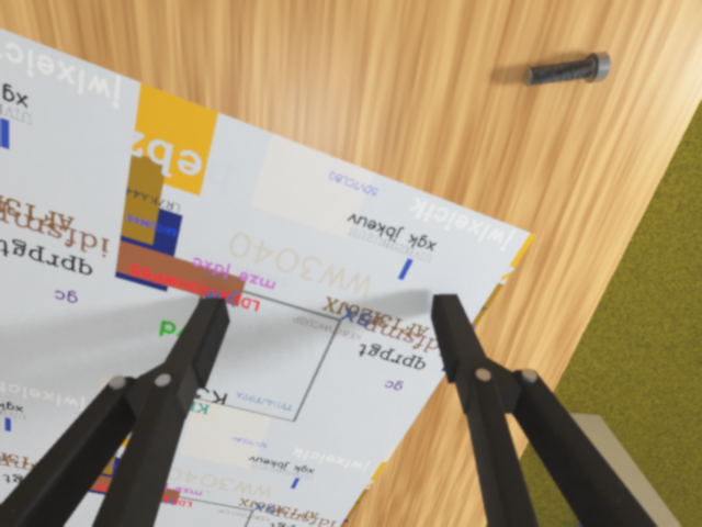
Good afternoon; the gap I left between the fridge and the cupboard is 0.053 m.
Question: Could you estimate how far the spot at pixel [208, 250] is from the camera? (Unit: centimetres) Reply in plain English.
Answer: About 16.3 cm.

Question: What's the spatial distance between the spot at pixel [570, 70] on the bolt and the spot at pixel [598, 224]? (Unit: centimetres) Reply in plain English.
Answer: It comes to 6.6 cm.

